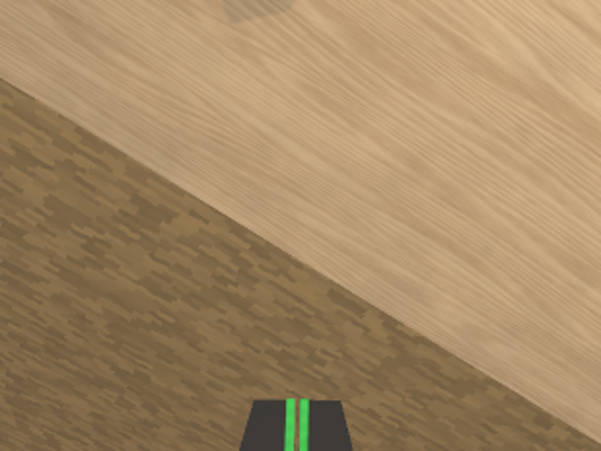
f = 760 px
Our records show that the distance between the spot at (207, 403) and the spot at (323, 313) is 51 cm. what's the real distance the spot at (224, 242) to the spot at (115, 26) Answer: 115.5 cm
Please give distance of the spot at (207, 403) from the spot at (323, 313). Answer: 51 cm
